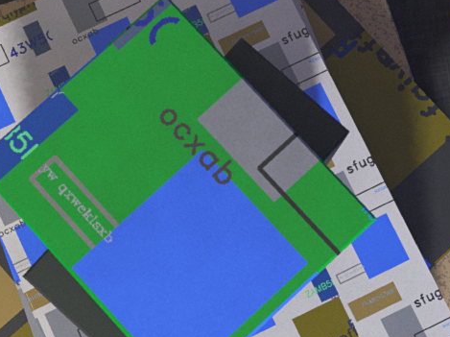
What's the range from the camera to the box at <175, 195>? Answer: 30.7 cm
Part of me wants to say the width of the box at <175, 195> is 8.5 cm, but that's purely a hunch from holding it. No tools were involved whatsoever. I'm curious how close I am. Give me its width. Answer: 8.6 cm
